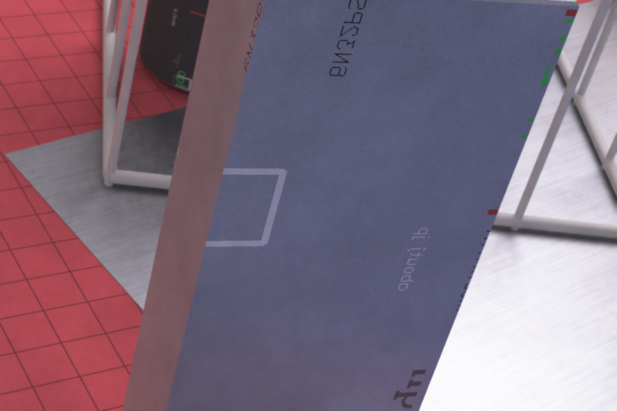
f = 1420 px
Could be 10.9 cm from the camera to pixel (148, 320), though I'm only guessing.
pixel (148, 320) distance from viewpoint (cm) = 42
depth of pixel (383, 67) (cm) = 34.3
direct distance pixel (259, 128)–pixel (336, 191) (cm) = 3.2
